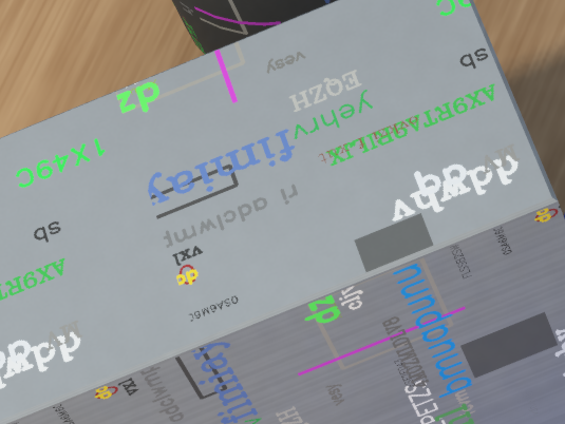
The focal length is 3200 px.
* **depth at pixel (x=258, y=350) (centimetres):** 62.8
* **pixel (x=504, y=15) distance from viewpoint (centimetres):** 75.4
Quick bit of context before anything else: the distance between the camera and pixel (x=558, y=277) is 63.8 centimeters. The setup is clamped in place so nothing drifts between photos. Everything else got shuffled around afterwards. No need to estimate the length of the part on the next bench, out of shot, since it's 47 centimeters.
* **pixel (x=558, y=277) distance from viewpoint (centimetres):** 63.8
